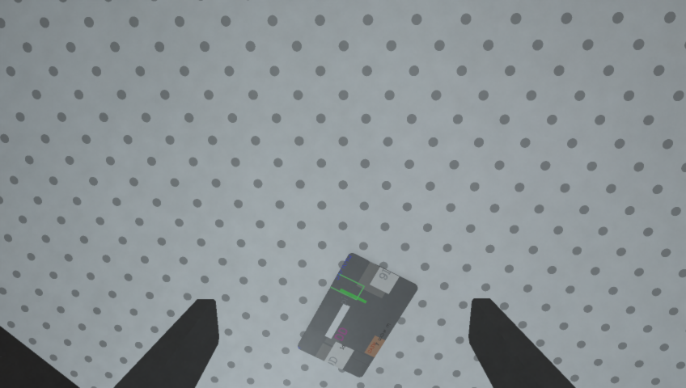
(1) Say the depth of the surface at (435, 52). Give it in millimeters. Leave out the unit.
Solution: 196
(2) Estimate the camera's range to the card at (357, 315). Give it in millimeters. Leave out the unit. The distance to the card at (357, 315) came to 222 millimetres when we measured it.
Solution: 222
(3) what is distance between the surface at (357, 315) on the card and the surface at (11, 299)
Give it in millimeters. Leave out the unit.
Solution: 241
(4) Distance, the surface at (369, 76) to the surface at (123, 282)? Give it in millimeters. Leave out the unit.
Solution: 210
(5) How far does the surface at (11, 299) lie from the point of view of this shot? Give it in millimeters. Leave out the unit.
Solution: 233
